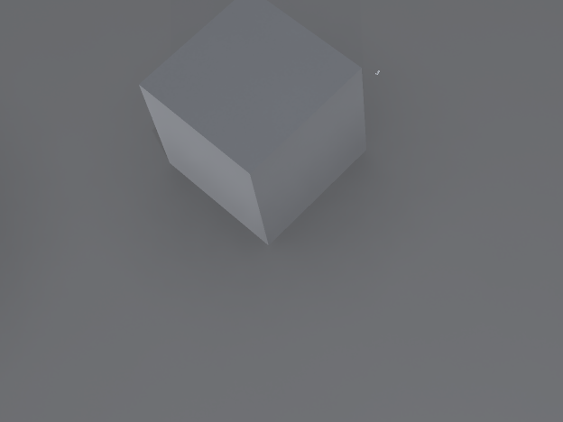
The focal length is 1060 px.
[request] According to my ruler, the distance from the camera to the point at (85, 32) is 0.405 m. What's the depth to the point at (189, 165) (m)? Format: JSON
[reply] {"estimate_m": 0.357}
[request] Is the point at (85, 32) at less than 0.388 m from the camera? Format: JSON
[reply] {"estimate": false}
